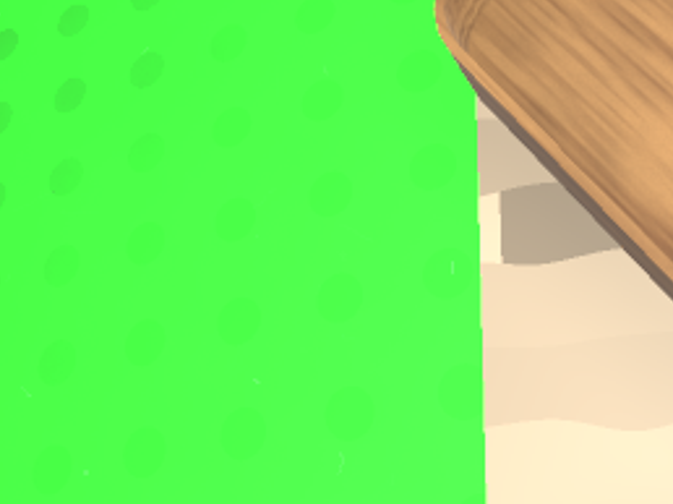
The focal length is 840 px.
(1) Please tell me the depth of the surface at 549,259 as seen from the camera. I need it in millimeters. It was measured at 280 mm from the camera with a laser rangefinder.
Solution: 280 mm
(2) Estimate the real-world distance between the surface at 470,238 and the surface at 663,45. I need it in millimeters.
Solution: 95 mm
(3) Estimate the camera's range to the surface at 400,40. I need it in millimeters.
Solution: 333 mm
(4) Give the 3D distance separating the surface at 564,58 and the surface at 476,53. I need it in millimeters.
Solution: 34 mm
